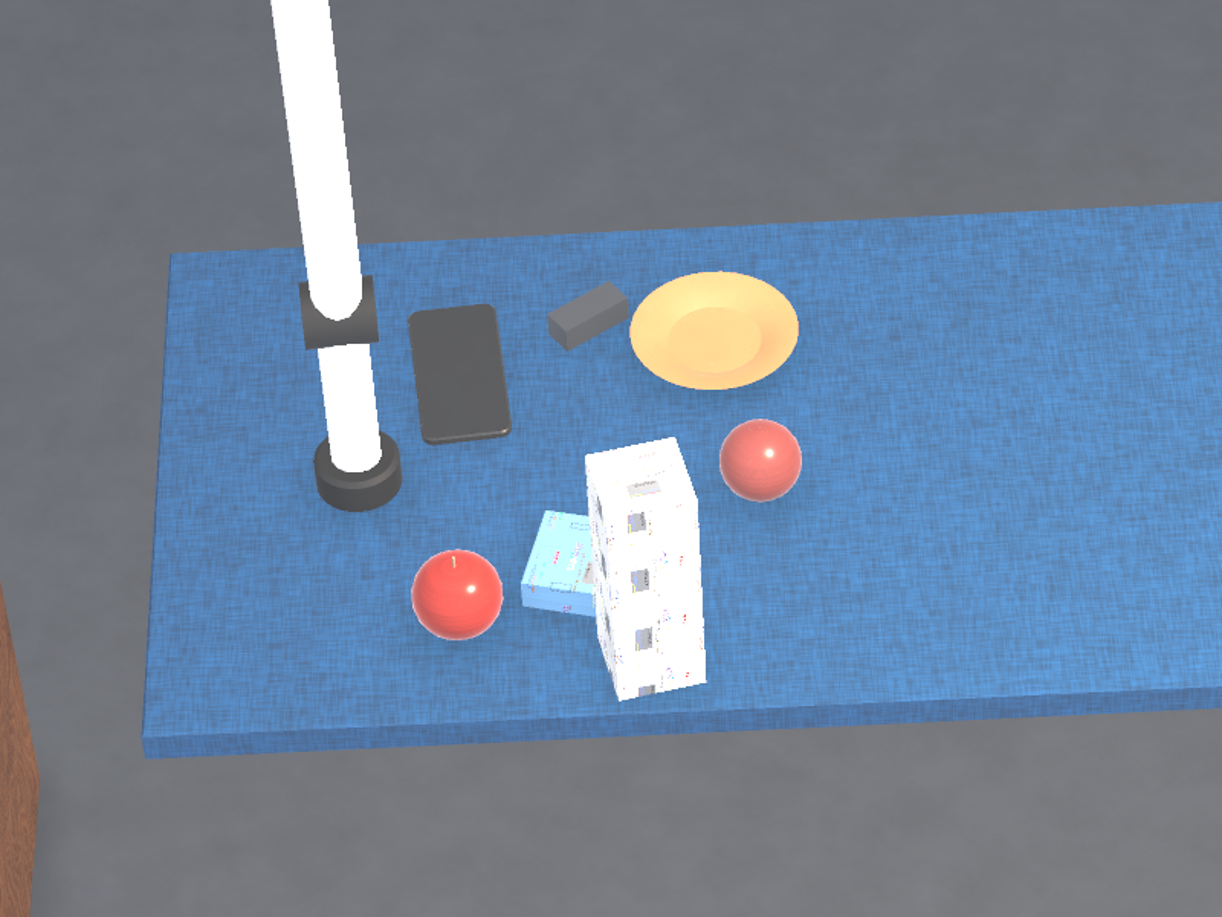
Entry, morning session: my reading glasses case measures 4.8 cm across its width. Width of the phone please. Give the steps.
Distance: about 405.0 cm
Opposite edges: (416, 379), (502, 369)
Apparent size = sqrt((502 - 416)^2 + (379 - 369)^2) = 87 px
Focal length: about 4870 px
Physical size = distance * apparent size / focal length = 405.0 * 87 / 4870 = 7.2 cm
